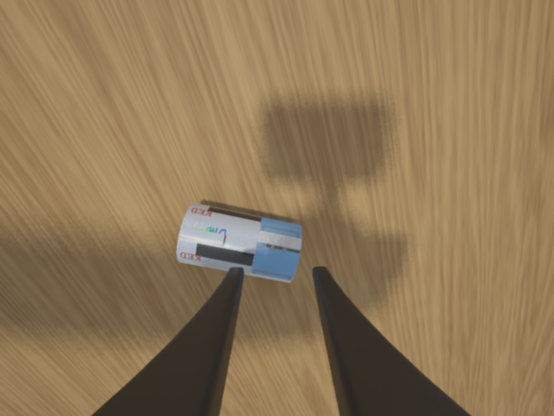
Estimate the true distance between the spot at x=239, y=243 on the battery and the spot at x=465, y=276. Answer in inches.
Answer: around 6.1 inches
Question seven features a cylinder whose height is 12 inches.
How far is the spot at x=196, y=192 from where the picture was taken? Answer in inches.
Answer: around 5.8 inches
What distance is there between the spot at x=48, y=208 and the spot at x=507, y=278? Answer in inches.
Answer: around 11.8 inches
